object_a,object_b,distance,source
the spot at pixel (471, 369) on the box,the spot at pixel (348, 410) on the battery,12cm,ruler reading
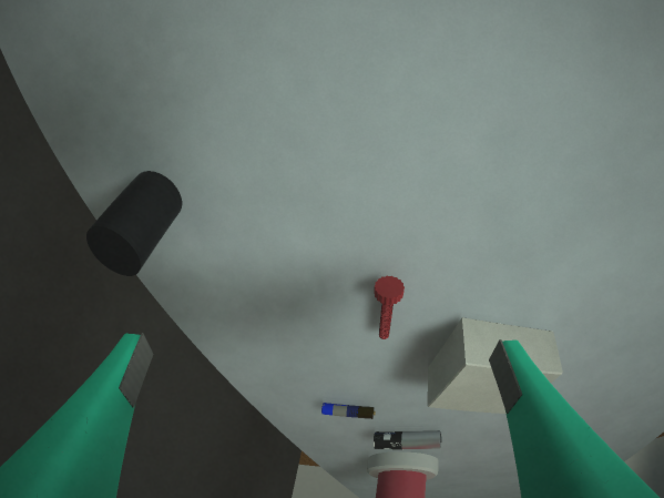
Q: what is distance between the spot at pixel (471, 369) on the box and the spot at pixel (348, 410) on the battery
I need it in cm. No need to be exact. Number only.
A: 12
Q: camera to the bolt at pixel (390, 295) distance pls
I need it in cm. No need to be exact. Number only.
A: 14
